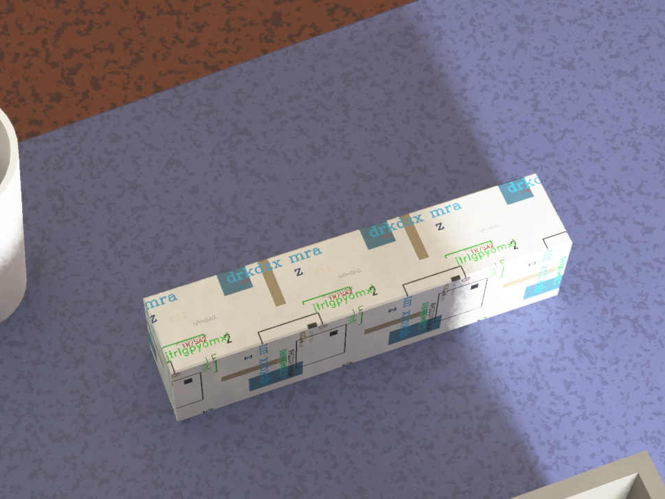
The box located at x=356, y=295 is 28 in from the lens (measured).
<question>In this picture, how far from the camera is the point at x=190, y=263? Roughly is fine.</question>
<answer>It's 30 in away.</answer>
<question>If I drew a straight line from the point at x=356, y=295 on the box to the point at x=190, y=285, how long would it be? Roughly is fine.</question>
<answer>Straight line: 3 in.</answer>
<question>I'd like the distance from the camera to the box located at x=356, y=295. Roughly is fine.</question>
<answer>The stated value is 28 in.</answer>
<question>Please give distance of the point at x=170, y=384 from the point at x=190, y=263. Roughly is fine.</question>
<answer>Straight line: 3 in.</answer>
